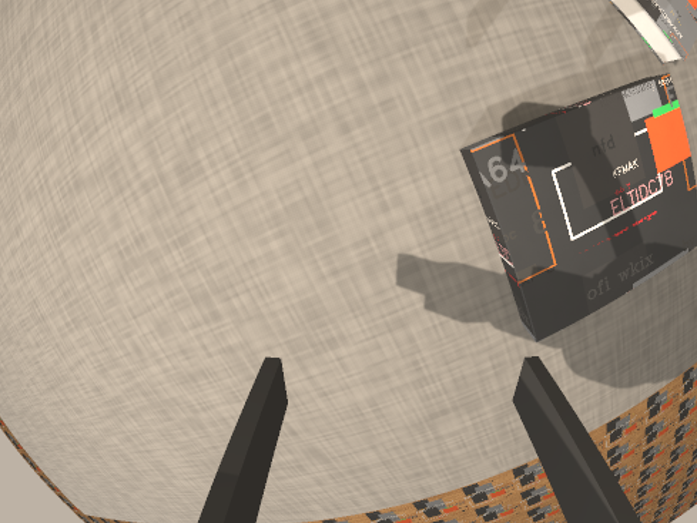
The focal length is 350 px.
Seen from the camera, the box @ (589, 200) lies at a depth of 17.3 centimetres.
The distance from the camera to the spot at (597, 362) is 23.7 centimetres.
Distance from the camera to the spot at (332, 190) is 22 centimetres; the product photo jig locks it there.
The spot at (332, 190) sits 22 centimetres from the camera.
